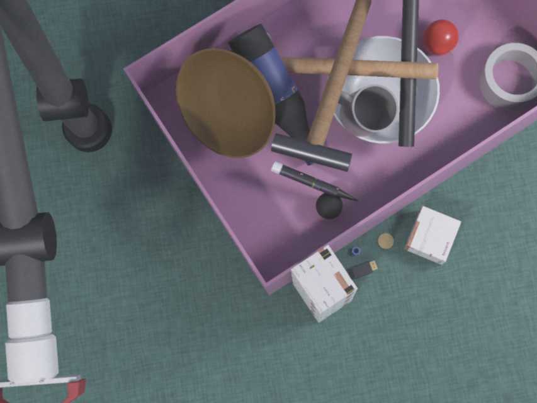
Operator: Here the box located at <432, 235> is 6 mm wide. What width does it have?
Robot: 6 mm can't be right. It looks like about 6 centimetres.
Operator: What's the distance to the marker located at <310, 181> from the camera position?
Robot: 136 centimetres
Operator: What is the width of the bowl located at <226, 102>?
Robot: 18 centimetres
